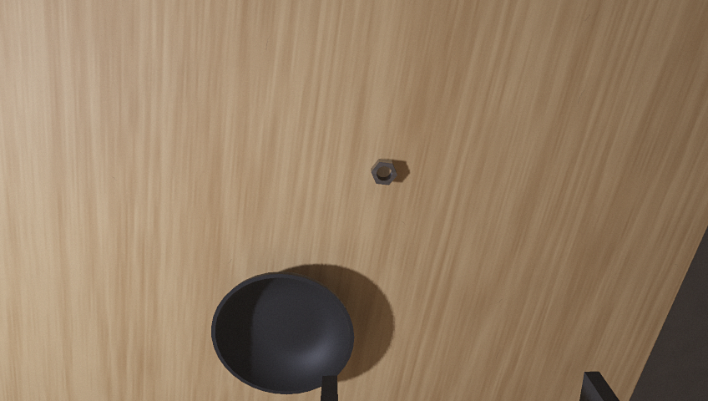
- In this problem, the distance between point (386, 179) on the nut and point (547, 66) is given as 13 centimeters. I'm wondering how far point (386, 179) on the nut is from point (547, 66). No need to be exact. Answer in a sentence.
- No need to estimate: it's 13 centimeters.
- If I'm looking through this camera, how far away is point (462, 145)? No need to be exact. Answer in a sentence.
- That's 35 centimeters.
